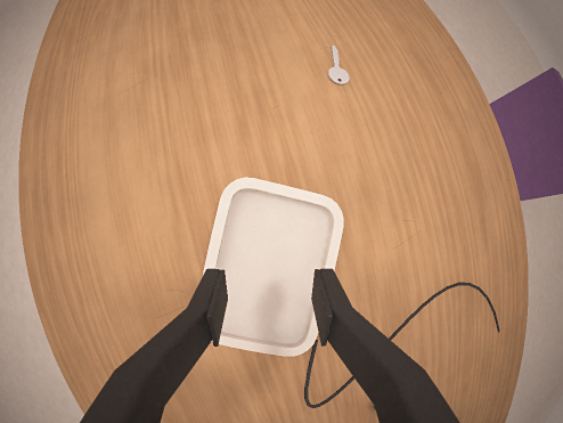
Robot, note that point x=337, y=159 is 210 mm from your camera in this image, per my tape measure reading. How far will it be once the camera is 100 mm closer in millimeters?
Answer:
110
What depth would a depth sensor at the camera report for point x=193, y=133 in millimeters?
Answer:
195
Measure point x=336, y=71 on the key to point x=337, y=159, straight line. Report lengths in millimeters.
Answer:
97
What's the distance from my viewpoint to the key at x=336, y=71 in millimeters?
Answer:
218
